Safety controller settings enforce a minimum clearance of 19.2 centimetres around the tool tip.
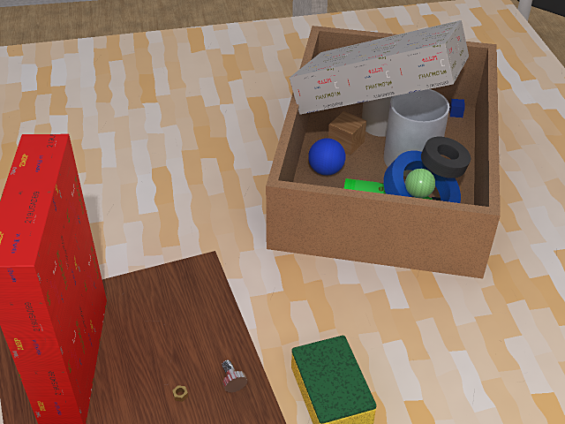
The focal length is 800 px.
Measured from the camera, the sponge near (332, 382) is 92.4 centimetres away.
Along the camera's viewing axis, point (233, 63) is 145.9 centimetres out.
